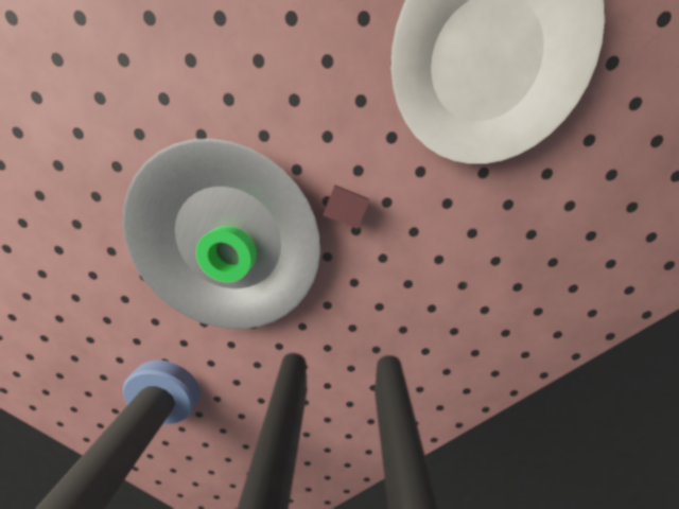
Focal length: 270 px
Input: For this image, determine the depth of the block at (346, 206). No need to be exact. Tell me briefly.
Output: The block at (346, 206) sits about 26 cm away.
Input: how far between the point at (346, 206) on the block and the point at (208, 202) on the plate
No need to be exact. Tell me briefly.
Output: Approximately 14 cm.
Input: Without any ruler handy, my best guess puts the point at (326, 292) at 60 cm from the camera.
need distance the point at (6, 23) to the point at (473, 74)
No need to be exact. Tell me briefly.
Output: About 40 cm.
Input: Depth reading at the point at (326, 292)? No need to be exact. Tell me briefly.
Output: The camera is 31 cm from the point at (326, 292).
